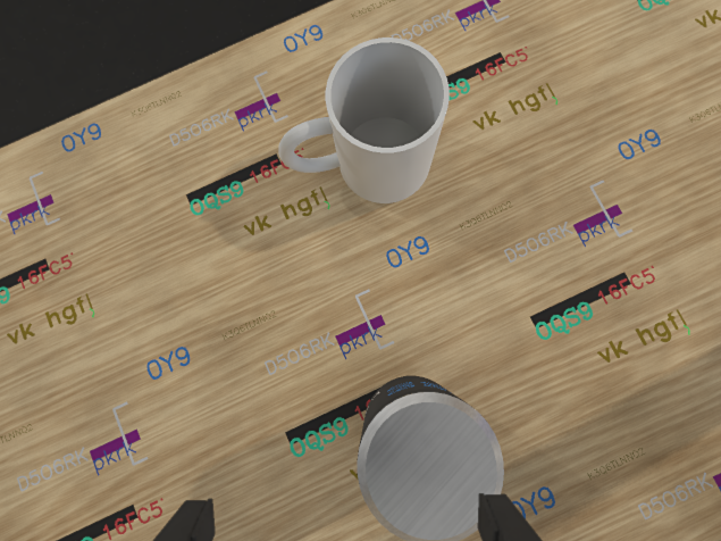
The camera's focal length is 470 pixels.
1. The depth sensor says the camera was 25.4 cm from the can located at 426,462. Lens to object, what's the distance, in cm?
25.4 cm
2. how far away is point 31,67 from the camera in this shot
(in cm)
approximately 160.7 cm
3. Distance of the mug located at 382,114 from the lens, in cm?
approximately 43 cm
